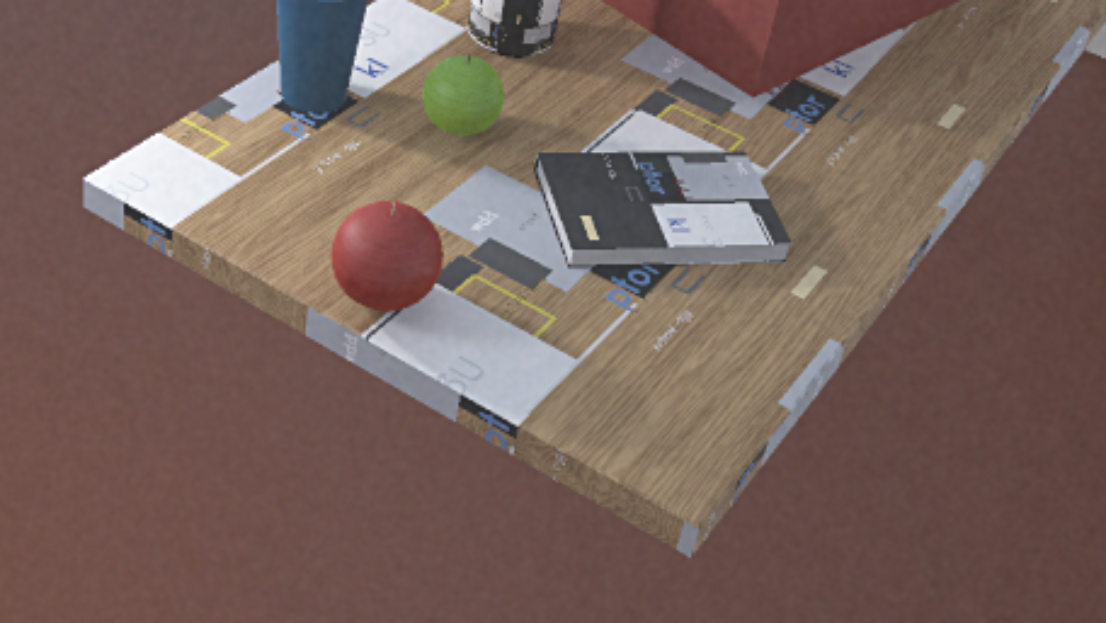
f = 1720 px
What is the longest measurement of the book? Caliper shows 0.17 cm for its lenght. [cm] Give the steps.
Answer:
0.17 cm can't be right, so I'll go by the picture.
Distance ≈ 128.8 cm
Endpoints: (550, 211), (773, 205)
Apparent size = √((773 − 550)² + (211 − 205)²) = 223 px
Real size = distance × apparent size ÷ focal length = 128.8 × 223 ÷ 1720 = 16.7 cm
